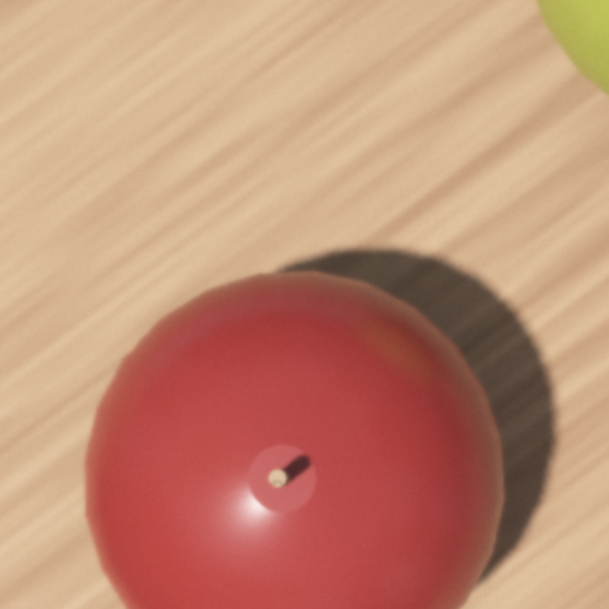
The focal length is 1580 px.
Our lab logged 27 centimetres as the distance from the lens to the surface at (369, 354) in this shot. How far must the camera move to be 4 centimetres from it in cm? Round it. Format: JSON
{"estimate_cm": 23}
